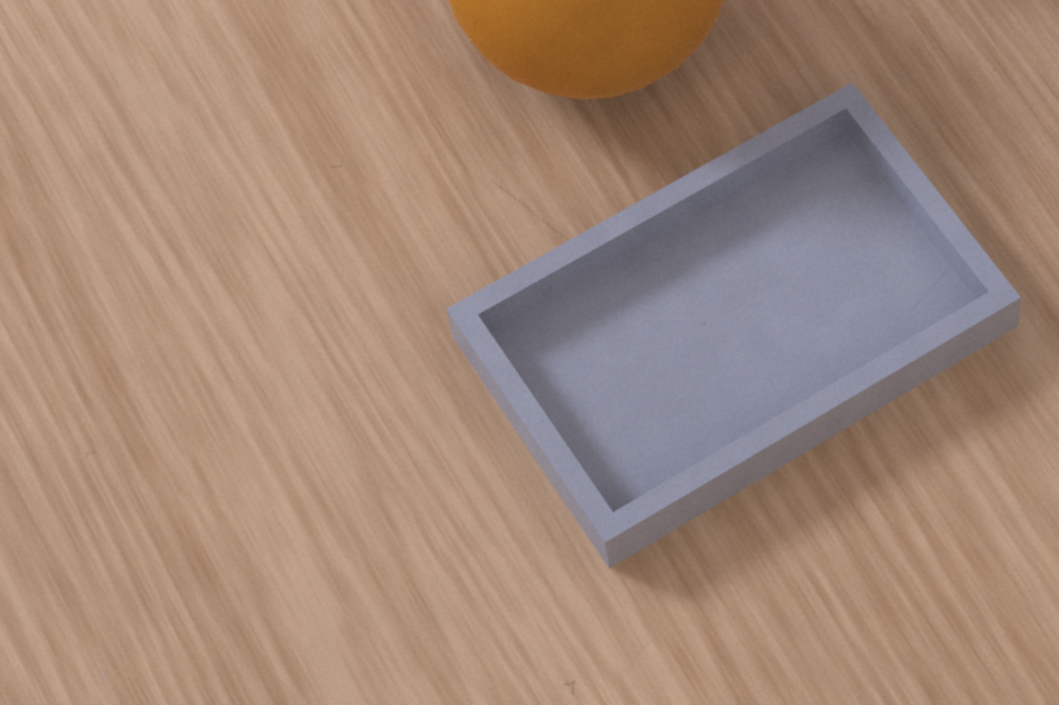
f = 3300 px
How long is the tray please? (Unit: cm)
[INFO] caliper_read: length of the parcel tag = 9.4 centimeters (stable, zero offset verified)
approximately 10.4 centimeters
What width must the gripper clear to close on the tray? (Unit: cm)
approximately 6.7 centimeters
